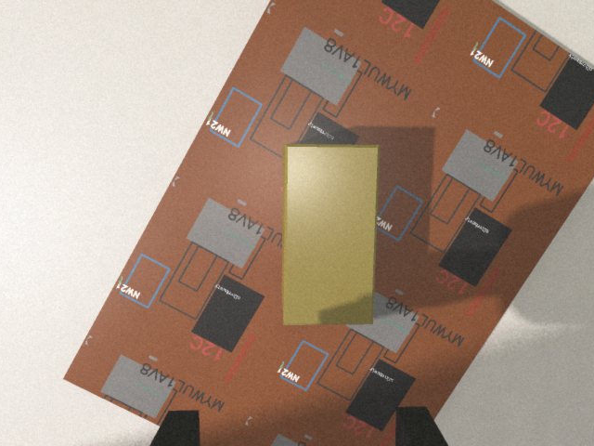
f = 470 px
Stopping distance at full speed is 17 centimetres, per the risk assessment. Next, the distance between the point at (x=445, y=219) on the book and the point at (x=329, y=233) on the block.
Approximately 6.3 centimetres.
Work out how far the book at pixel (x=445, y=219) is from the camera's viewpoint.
It's roughly 18.7 centimetres from the lens.
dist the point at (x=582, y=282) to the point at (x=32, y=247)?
They're about 23.3 centimetres apart.
